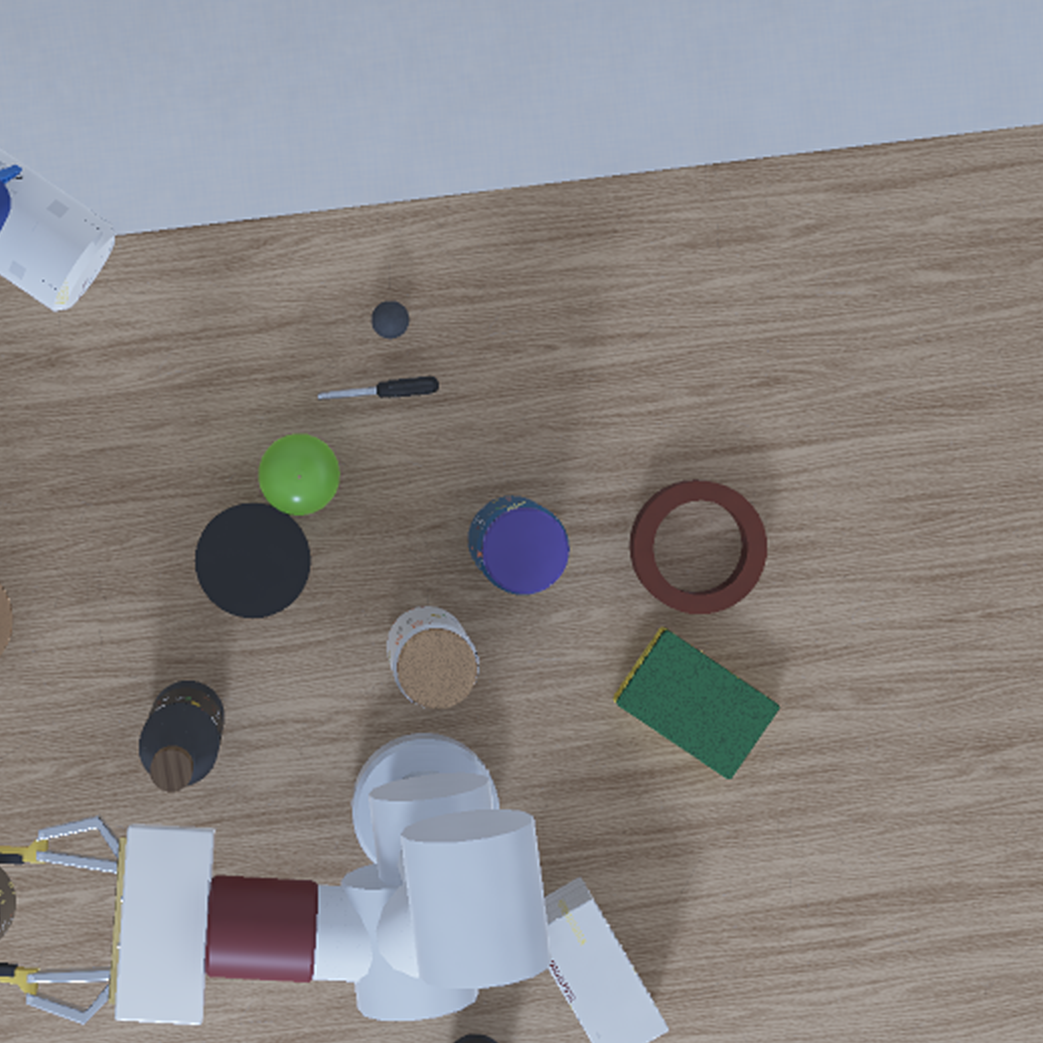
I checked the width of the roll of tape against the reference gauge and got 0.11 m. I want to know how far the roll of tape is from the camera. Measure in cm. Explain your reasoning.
True span ~ 11.0 cm (given)
Opposite edges: (650, 498), (746, 594)
Apparent span = sqrt((746 - 650)**2 + (594 - 498)**2) = 136 px
Focal length ~ 2130 px
Depth = focal length * true span / apparent span = 2130 * 11.0 / 136 = 172.3 cm
